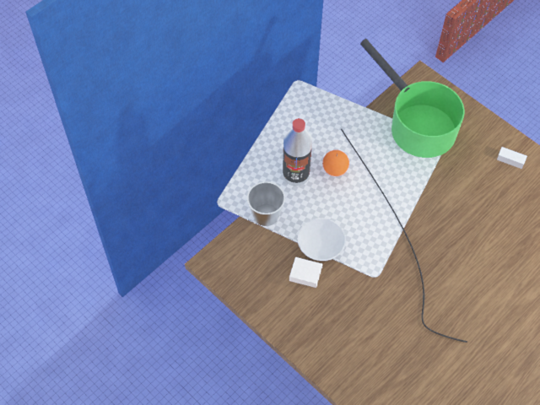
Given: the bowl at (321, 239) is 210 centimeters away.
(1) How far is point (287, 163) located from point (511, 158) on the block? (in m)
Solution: 0.56 meters.
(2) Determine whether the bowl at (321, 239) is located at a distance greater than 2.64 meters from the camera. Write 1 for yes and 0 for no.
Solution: 0
